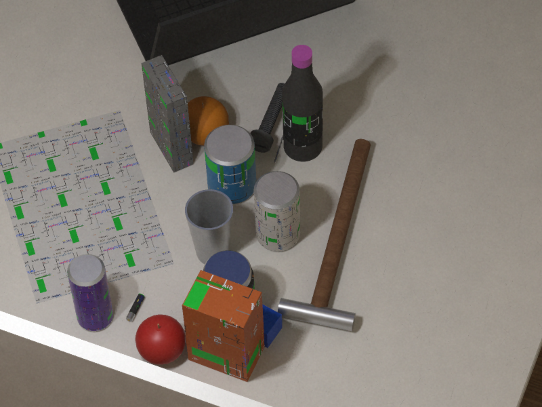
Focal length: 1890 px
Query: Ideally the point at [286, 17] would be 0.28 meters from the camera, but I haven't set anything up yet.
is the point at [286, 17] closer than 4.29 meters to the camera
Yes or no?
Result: yes
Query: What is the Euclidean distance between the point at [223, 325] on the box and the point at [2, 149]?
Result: 0.55 meters
